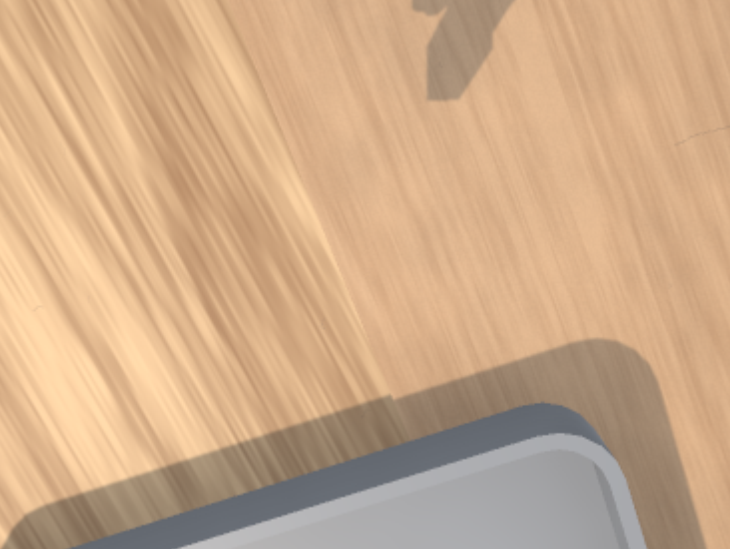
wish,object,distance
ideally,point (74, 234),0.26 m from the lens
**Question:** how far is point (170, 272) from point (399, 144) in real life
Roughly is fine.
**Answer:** 0.08 m or so.

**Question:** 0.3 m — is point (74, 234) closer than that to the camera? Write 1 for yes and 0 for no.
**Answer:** 1

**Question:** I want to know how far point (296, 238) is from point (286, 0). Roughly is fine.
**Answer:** I'd say 0.07 m.

